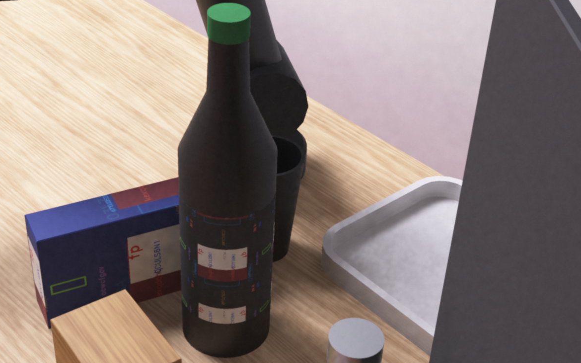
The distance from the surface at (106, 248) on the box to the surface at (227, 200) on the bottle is 149 millimetres.
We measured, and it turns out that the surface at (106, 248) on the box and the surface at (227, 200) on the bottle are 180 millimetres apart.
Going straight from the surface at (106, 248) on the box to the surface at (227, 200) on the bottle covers 180 millimetres.
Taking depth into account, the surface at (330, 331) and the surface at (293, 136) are 634 millimetres apart.
